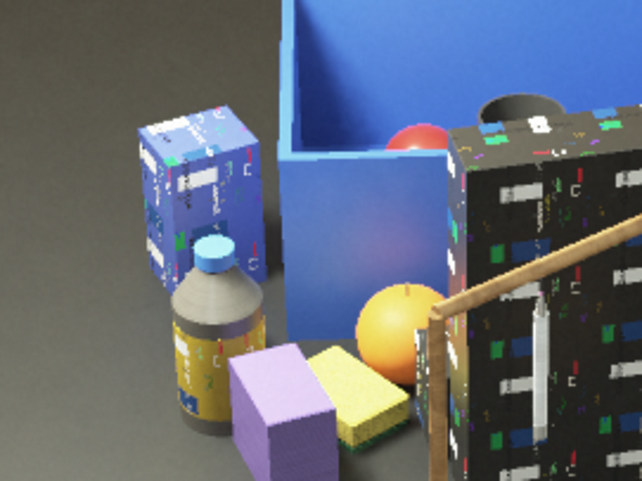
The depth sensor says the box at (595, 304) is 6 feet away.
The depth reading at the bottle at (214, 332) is 6 feet.
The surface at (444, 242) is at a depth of 7 feet.
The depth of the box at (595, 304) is 6 feet.
